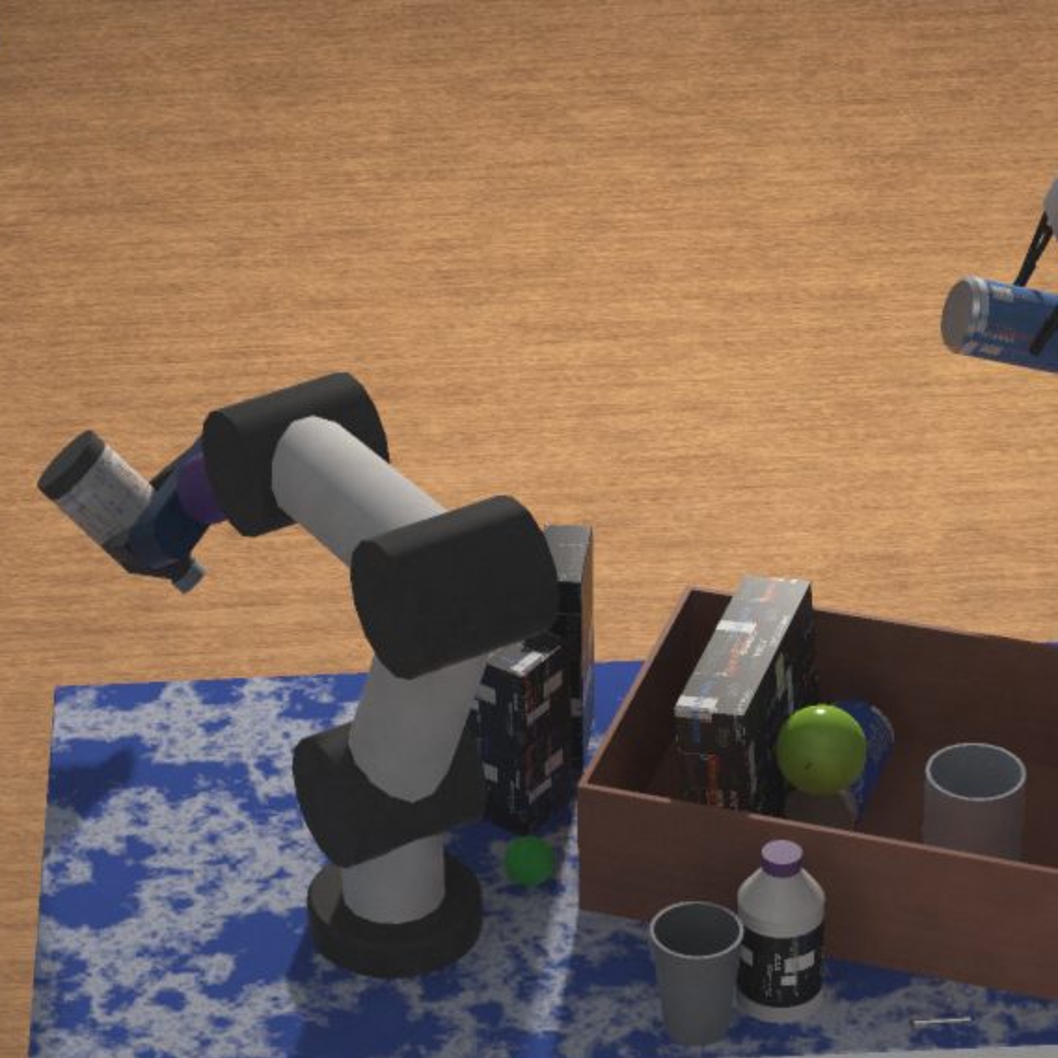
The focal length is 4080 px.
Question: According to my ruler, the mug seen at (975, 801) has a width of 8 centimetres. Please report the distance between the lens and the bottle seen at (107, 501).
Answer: The depth is 364 centimetres.

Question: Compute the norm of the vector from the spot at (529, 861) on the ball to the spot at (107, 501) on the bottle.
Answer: I get 52 centimetres.

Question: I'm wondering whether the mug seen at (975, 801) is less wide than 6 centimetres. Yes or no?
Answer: No

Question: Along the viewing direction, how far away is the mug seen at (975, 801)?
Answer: It's 333 centimetres away.

